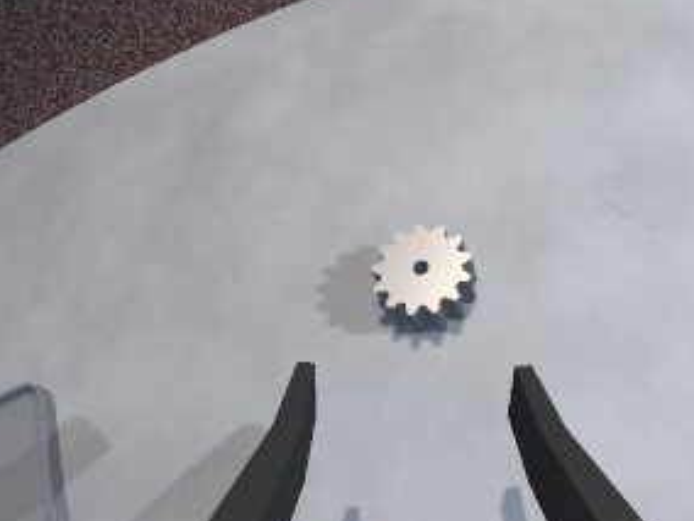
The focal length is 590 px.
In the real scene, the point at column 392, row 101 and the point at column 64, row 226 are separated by 223 mm, point to point.
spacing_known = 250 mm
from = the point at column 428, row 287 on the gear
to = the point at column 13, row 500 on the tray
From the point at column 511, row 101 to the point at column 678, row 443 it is 192 mm.
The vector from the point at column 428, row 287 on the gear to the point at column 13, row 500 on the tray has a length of 250 mm.
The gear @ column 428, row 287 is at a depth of 237 mm.
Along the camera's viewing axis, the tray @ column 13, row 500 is 269 mm out.
